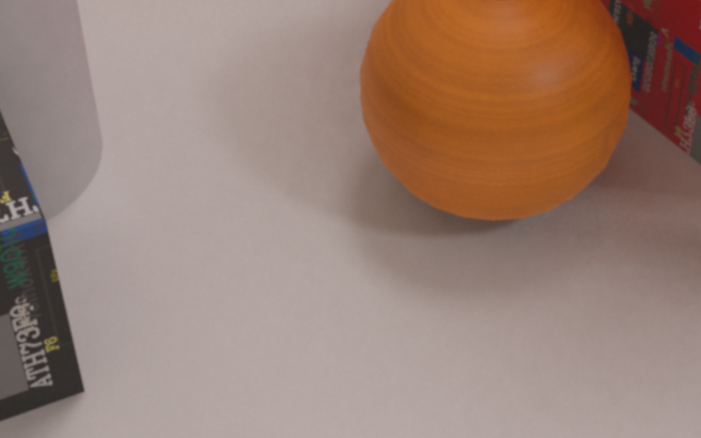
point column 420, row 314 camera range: 47.7 cm.
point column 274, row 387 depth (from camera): 46 cm.
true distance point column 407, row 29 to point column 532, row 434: 12.3 cm.
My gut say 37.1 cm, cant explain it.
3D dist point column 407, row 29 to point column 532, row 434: 12.3 cm.
